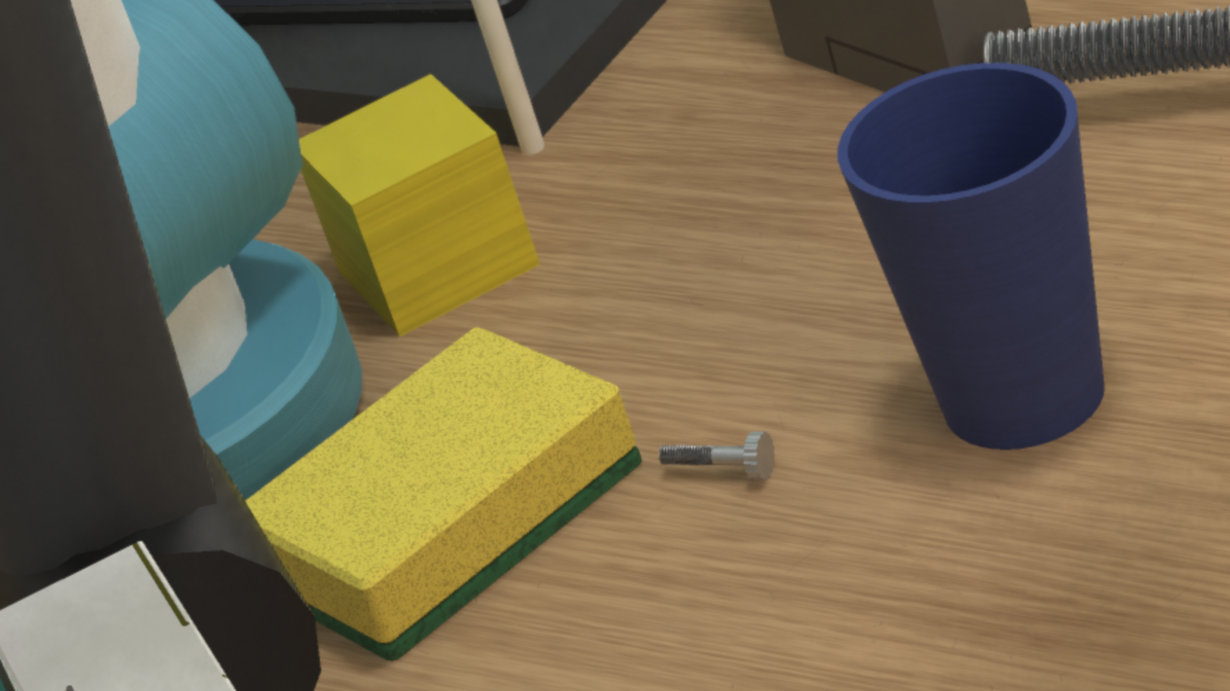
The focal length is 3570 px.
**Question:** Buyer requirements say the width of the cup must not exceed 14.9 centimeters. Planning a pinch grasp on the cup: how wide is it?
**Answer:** approximately 5.8 centimeters

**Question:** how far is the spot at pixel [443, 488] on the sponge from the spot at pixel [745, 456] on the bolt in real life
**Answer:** approximately 8.8 centimeters

